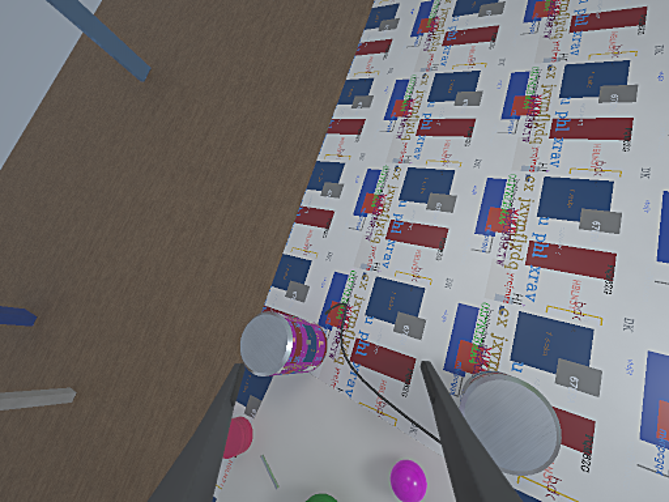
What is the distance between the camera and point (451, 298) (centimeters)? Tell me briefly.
It's about 39.7 cm away.

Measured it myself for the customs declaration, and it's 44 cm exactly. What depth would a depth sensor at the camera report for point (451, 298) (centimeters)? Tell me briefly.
From what you told me, 44 cm.

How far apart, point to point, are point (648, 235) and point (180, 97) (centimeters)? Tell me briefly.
It comes to 296.1 cm.

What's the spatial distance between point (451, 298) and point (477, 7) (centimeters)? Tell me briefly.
I get 57.4 cm.

